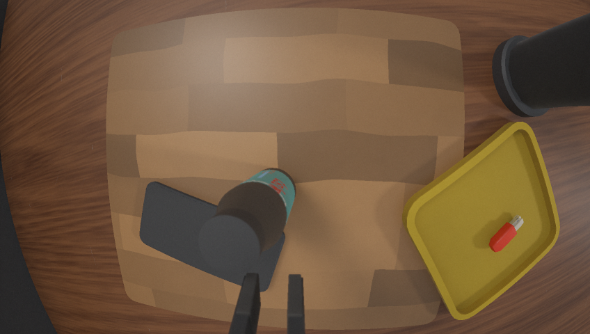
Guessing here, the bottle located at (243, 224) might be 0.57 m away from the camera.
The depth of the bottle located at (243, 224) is 0.12 m.
